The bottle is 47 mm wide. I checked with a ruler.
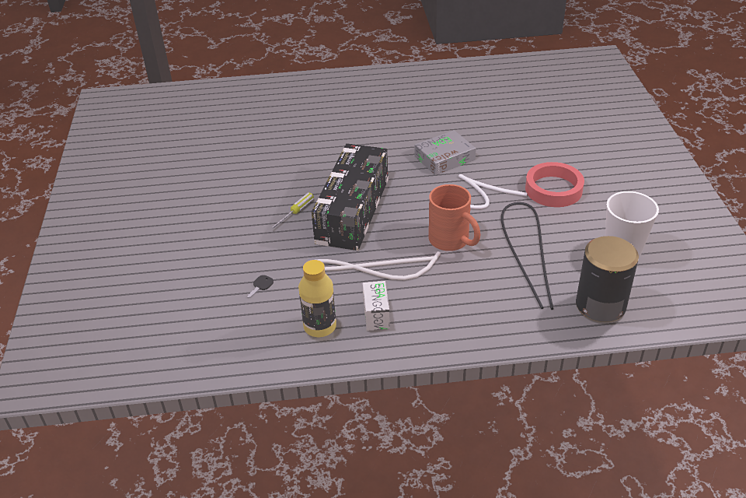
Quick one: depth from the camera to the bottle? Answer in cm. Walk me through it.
True size = 4.7 cm, as given
Edge pixels: (300, 300), (333, 296)
Size in pixels = √((333 - 300)² + (300 - 296)²) = 33 px
Focal length ≈ 840 px
Depth = focal length · true size / size in pixels = 840 · 4.7 / 33 = 119.6 cm
